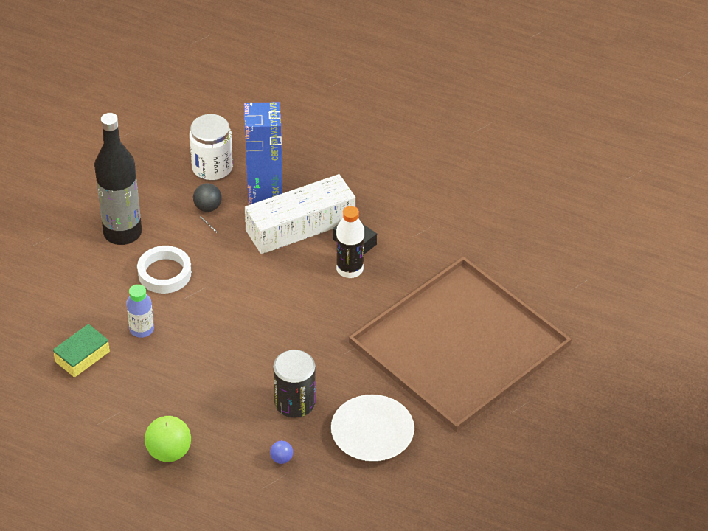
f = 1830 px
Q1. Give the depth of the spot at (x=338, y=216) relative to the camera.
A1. 3.6 meters

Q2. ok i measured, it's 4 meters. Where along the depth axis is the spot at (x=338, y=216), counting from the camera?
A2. 4 meters

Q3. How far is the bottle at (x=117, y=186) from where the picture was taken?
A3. 3.8 meters

